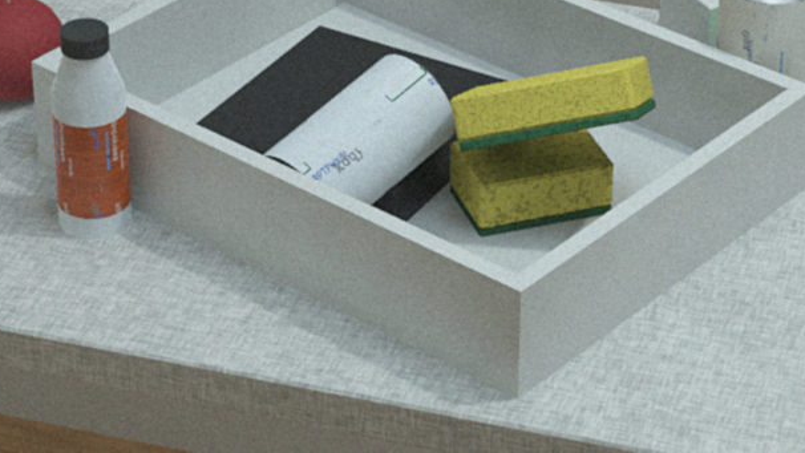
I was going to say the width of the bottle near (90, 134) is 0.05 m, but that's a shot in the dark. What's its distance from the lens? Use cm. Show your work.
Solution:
Real span ≈ 4.5 cm
Edges: (54, 130), (127, 126)
Apparent span = √((127 - 54)² + (130 - 126)²) = 73 px
Focal length ≈ 2900 px
Distance from the camera = focal length · real span / apparent span = 2900 · 4.5 / 73 = 178.8 cm
